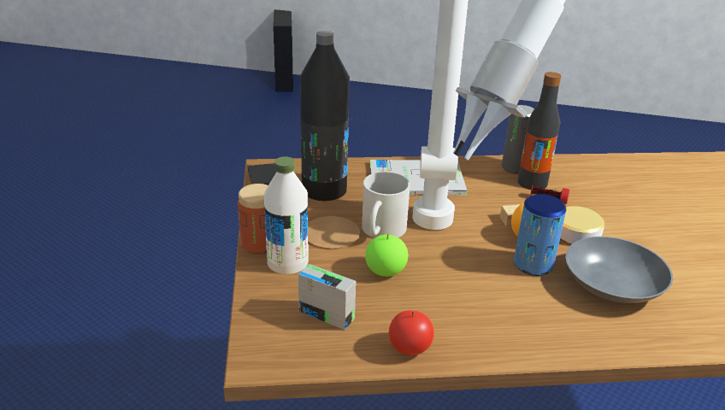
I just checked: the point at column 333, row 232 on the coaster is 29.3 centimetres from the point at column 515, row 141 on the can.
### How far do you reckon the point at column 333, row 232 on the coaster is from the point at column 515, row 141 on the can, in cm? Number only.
29.3

